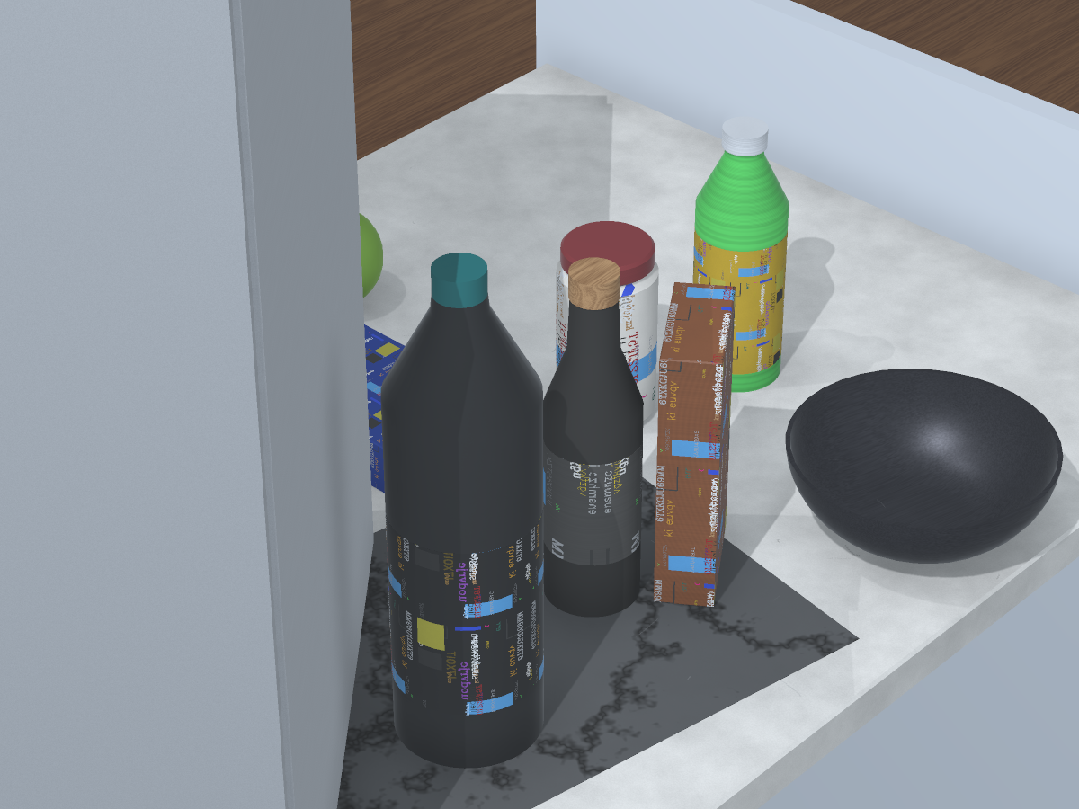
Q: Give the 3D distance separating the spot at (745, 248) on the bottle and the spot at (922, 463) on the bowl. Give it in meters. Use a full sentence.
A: The segment joining the spot at (745, 248) on the bottle and the spot at (922, 463) on the bowl has a length of 0.18 m.
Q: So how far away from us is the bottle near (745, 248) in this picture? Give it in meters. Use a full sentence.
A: The distance from the camera to the bottle near (745, 248) is 1.94 m.
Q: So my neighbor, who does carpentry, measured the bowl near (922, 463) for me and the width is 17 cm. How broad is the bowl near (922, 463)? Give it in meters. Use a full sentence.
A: The bowl near (922, 463) has a width of 0.17 m.
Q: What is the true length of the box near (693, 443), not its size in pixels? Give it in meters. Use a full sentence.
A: The span of the box near (693, 443) along its longest direction is 0.2 m.
